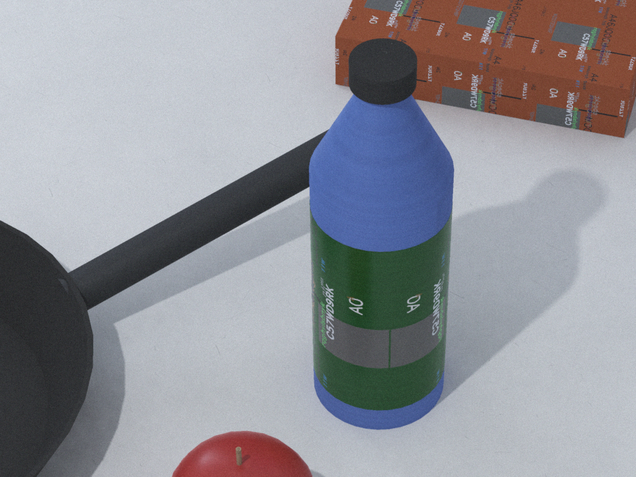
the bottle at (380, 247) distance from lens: 87.7 centimeters.
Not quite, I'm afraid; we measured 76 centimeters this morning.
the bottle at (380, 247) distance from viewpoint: 76 centimeters.
